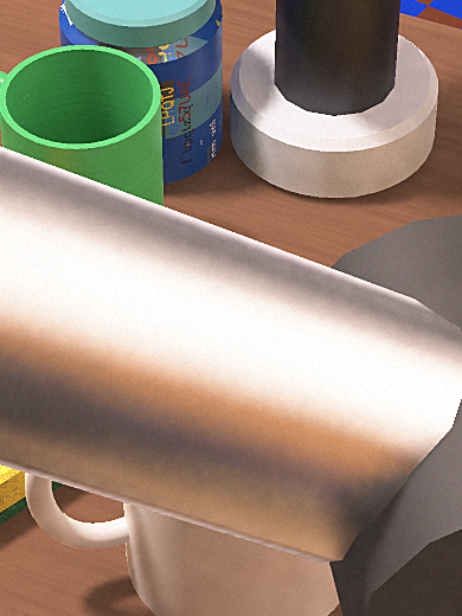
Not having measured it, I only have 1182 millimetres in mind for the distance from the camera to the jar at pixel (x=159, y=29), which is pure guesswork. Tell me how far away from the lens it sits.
about 964 millimetres
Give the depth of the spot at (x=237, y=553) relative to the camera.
about 808 millimetres
